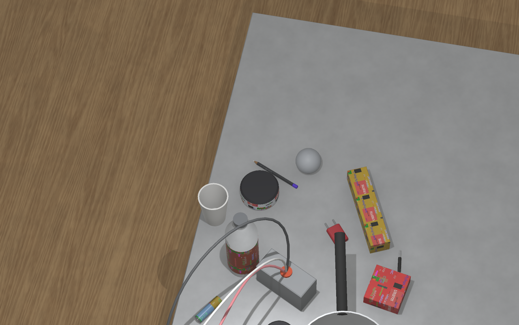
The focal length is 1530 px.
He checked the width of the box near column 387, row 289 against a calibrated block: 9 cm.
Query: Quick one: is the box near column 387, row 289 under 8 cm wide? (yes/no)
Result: no
